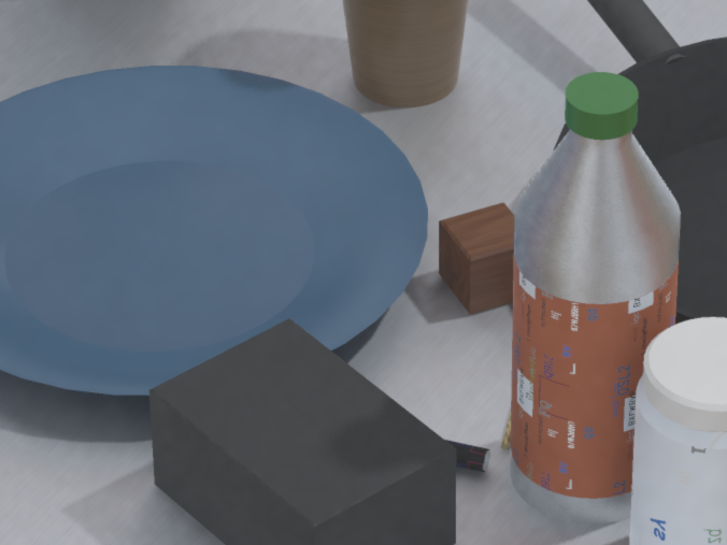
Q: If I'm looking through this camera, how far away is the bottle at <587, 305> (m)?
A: 1.6
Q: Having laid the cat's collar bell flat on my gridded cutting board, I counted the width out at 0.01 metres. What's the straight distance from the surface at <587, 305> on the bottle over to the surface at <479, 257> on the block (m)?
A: 0.18
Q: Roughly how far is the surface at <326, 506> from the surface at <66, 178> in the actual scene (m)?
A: 0.33
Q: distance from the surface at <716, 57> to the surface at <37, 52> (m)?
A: 0.35
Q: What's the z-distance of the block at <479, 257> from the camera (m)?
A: 1.77
